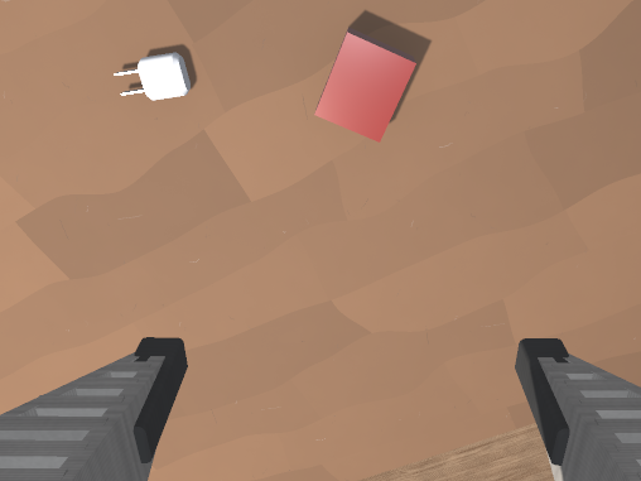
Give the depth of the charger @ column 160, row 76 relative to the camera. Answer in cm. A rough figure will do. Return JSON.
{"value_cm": 37}
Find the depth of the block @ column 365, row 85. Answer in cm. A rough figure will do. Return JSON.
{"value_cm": 35}
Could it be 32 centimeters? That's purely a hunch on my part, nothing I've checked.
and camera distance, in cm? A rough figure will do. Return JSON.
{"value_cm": 35}
